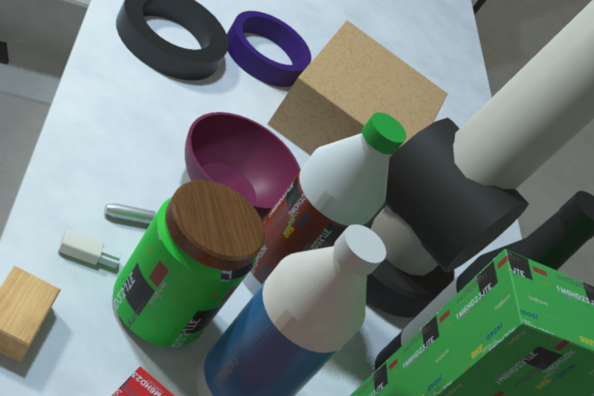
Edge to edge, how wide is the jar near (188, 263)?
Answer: 74 mm
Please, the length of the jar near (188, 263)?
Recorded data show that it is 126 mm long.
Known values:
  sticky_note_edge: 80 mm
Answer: 126 mm
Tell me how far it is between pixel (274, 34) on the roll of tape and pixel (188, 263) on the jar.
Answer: 481 mm
